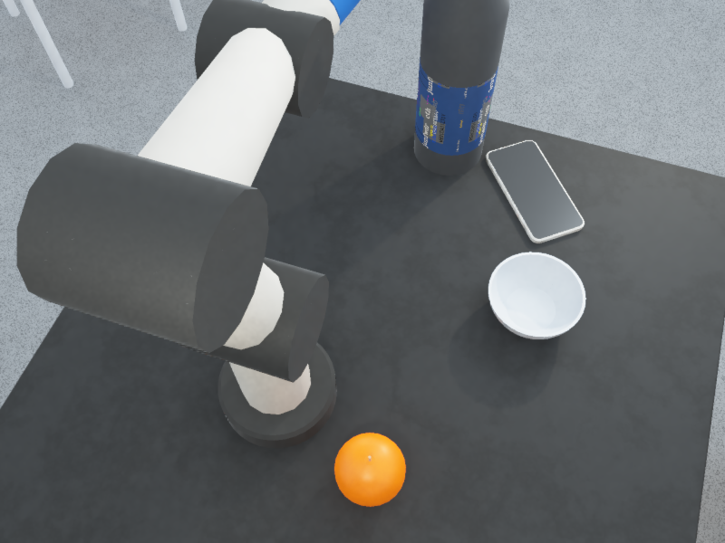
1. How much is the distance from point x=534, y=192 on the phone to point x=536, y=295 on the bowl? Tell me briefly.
Straight line: 5.6 inches.
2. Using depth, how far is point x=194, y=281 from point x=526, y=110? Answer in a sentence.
It's about 72.4 inches.
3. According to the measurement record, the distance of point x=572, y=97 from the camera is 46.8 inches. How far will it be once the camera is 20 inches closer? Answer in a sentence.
That comes to 26.8 inches.
